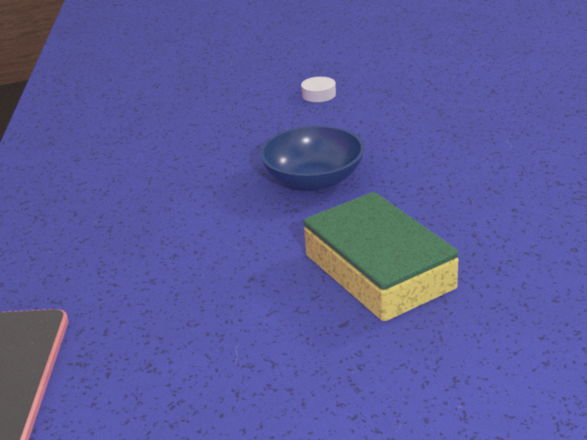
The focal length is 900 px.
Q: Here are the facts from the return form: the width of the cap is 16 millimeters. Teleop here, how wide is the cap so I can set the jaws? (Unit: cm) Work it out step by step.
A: Actual size = 1.6 cm (from the question)
Answer: 1.6 cm
